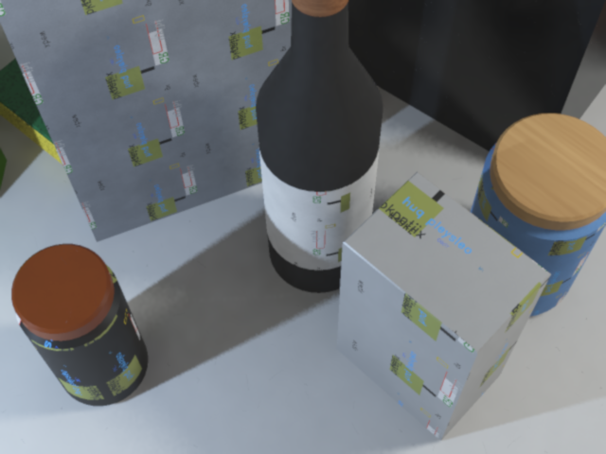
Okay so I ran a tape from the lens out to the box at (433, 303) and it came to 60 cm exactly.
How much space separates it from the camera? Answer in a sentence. The depth is 60 cm.
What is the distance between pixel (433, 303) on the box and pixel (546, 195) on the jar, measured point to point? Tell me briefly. 13 cm
